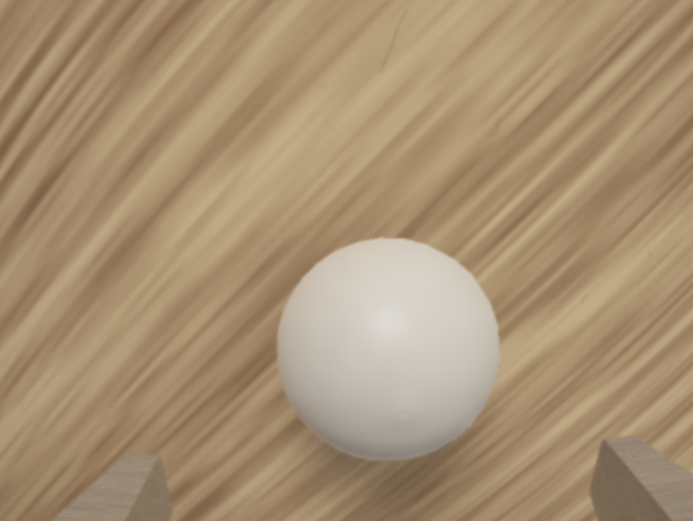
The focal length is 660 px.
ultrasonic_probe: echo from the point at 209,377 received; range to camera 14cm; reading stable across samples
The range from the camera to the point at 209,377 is 14cm.
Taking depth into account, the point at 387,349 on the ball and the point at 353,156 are 4cm apart.
